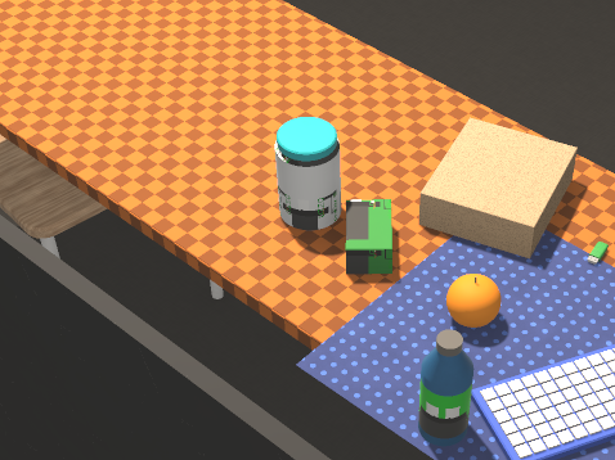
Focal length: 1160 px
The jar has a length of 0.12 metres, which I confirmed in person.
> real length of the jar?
0.12 metres
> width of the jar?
0.07 metres
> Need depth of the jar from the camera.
1.21 metres
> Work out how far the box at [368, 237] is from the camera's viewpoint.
1.22 metres
